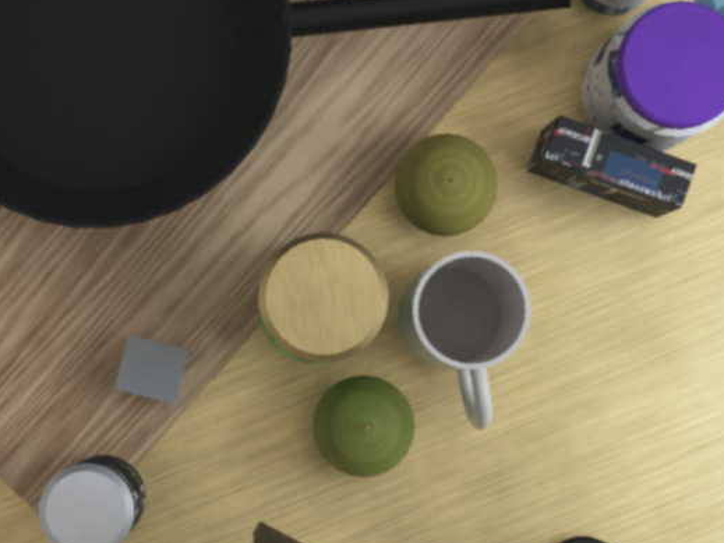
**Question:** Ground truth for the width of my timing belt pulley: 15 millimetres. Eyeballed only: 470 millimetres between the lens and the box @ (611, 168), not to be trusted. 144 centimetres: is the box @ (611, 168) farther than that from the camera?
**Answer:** No.

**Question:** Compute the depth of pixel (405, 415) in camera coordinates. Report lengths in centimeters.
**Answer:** The distance between the lens and pixel (405, 415) is 113.9 centimetres.

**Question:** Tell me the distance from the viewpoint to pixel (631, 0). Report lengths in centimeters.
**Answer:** Pixel (631, 0) sits 115.6 centimetres from the camera.

